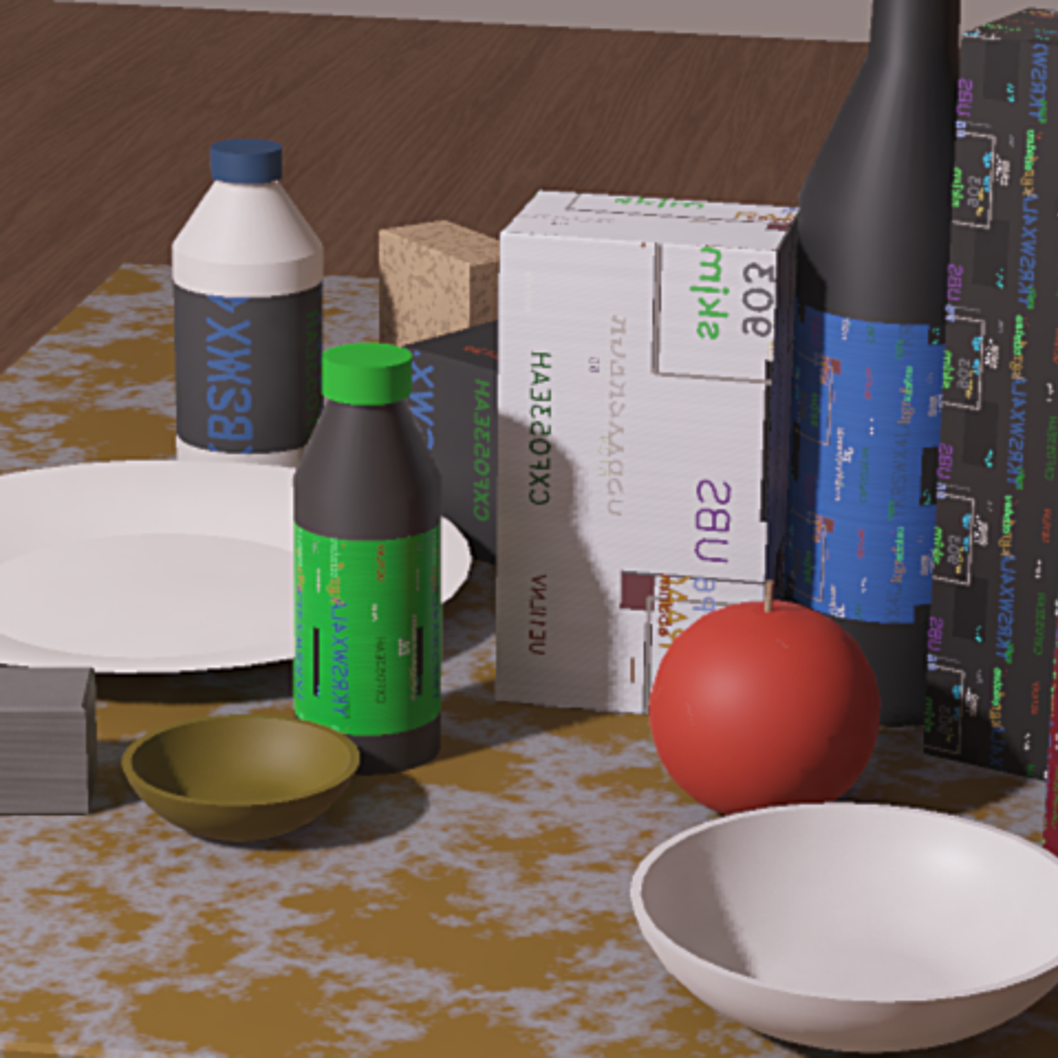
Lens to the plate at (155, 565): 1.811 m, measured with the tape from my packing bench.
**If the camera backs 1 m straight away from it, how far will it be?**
2.811 m

